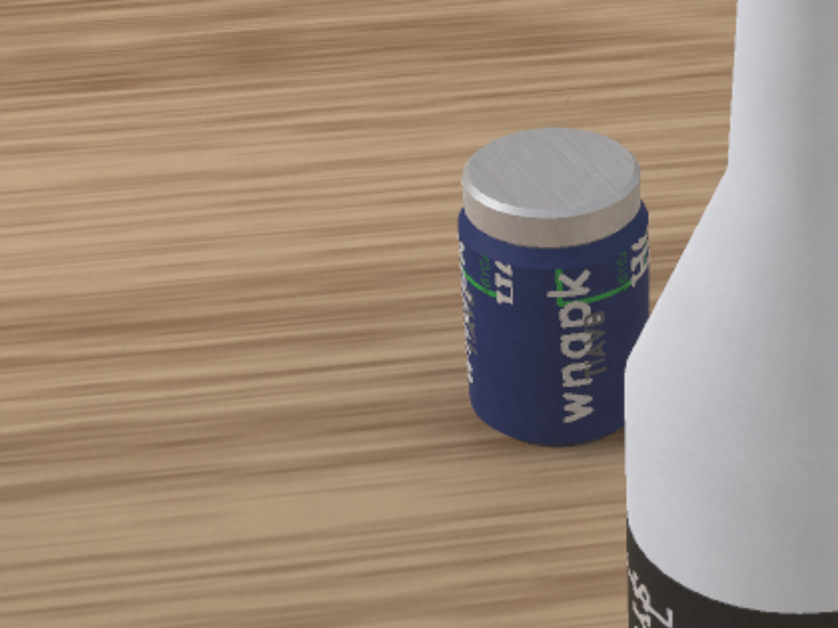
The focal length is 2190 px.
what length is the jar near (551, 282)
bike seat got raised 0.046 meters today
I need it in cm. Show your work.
Depth ≈ 76.0 cm
Edges: (550, 128), (557, 445)
Size in the image = sqrt((557 - 550)^2 + (445 - 128)^2) = 317 px
Actual size = depth * size in the image / focal length = 76.0 * 317 / 2190 = 11.0 cm
